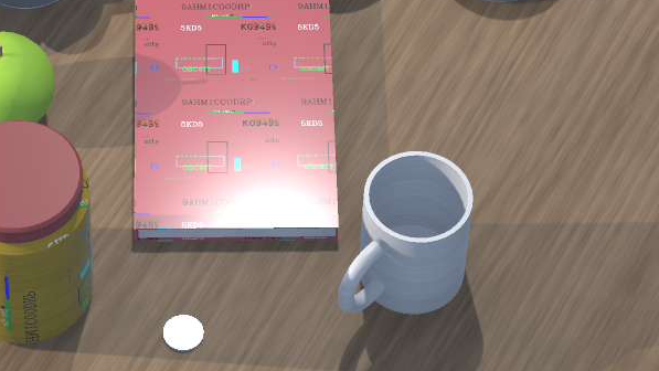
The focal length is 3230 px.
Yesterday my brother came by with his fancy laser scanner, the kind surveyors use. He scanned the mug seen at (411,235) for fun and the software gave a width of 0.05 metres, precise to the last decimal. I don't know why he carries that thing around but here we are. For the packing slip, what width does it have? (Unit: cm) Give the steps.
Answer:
Physical span = 5.0 cm, as given
So the width is 5.0 cm.
